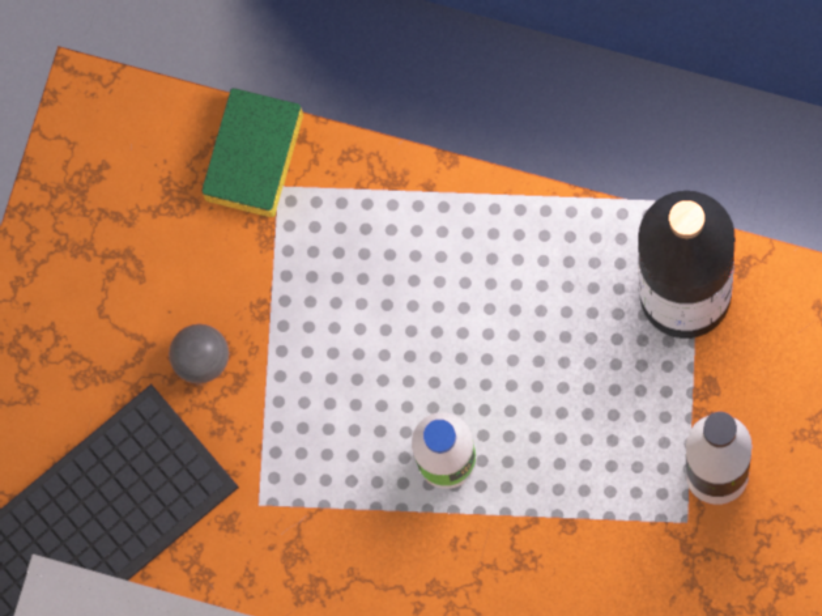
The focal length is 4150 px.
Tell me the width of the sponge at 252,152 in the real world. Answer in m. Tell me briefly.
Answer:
About 0.07 metres across.
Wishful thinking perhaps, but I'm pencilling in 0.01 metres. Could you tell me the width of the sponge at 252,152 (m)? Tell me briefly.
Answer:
Approximately 0.07 metres.
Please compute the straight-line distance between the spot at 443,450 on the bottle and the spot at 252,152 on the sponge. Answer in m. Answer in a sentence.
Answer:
The distance is about 0.37 metres.
